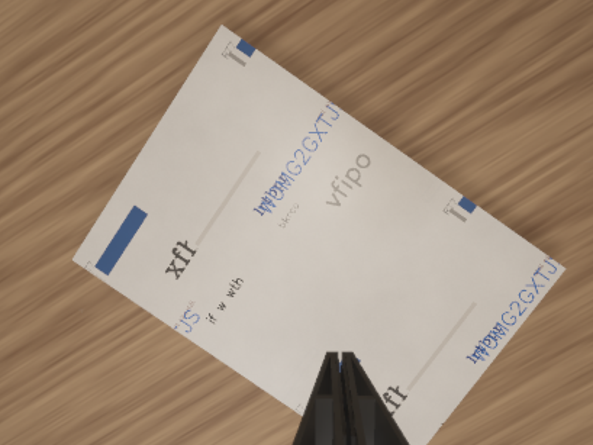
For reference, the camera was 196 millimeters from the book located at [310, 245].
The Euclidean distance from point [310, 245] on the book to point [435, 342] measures 77 millimeters.
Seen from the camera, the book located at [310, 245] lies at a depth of 196 millimeters.
